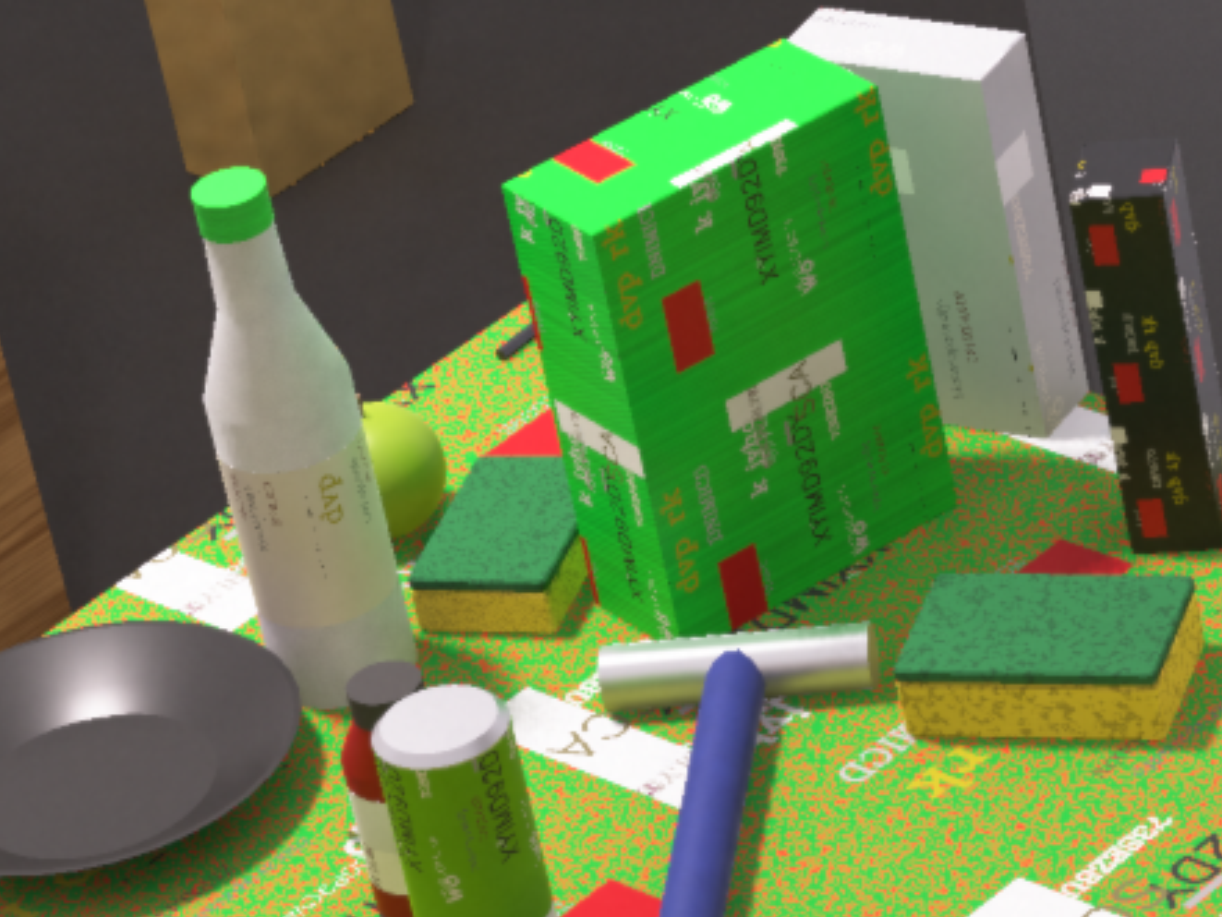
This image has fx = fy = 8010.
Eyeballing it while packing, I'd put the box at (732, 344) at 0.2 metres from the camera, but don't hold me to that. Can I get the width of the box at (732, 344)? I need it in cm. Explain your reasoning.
Depth ≈ 324.1 cm
Edge pixels: (545, 383), (919, 300)
Span in pixels = √((919 − 545)² + (383 − 300)²) = 383 px
Physical span = depth × span in pixels / focal length = 324.1 × 383 / 8010 = 15.5 cm
